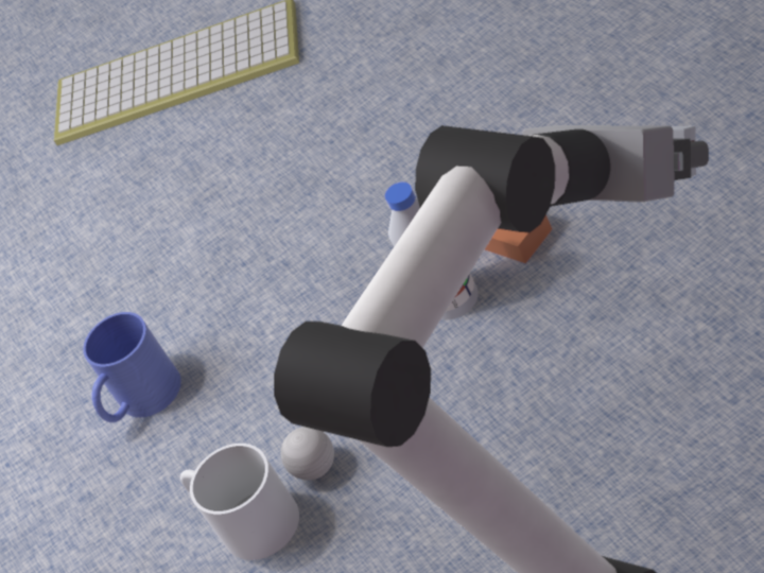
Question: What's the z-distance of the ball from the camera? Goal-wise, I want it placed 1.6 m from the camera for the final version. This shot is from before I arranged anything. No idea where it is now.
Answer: ~2 m

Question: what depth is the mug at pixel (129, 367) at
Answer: ~2.15 m

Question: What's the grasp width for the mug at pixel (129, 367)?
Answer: ~0.09 m

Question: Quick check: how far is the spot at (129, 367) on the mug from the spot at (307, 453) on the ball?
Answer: ~0.26 m

